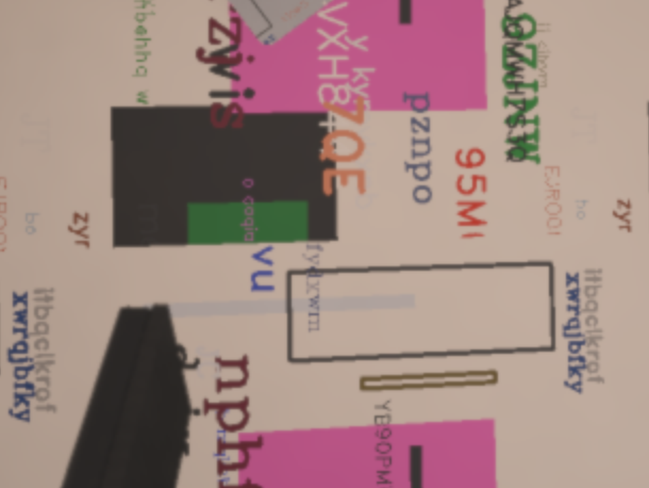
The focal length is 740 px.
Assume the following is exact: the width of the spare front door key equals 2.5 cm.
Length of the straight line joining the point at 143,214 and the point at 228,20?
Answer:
6.2 cm
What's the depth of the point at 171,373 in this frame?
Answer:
9.4 cm
